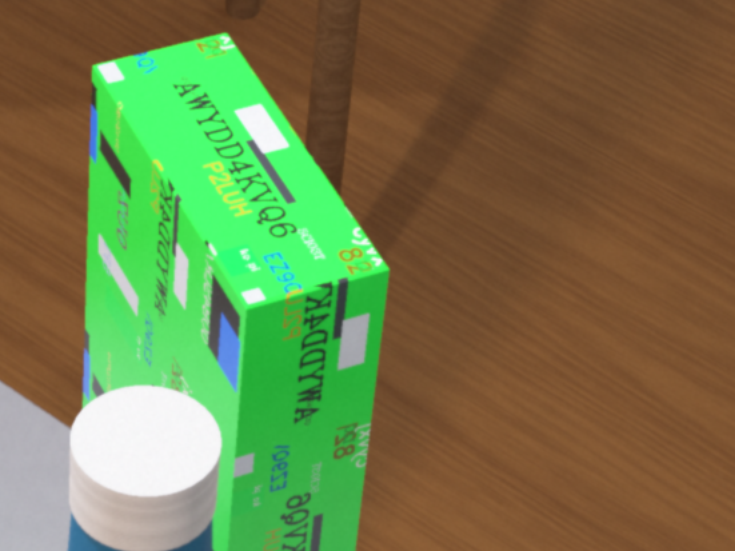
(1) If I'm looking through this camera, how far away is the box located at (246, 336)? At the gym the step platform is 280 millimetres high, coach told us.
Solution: About 714 millimetres.
